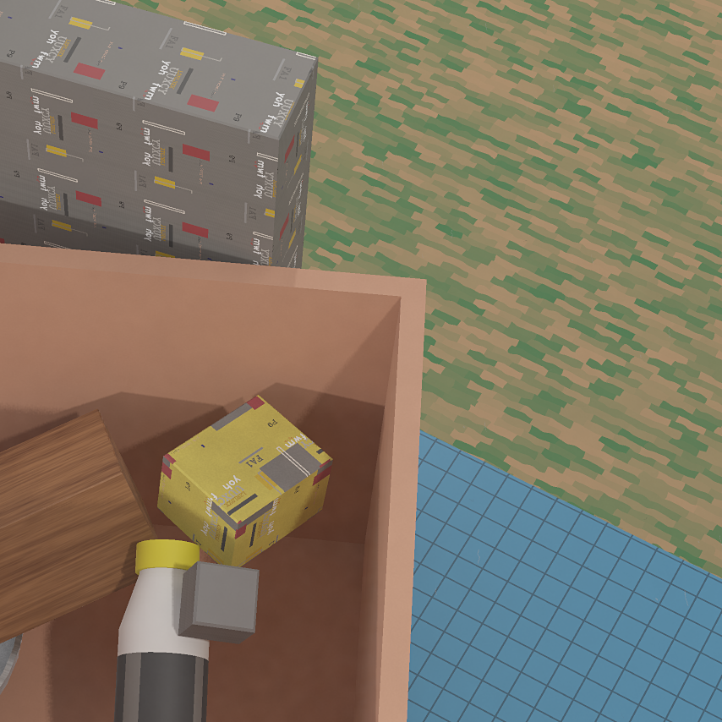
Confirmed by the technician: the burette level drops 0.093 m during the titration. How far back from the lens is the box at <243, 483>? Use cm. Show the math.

True size ~ 7.3 cm
Edge pixels: (179, 527), (307, 437)
Apparent size = sqrt((307 - 179)**2 + (527 - 437)**2) = 156 px
Focal length ~ 2000 px
Distance = focal length * true size / apparent size = 2000 * 7.3 / 156 = 93.6 cm
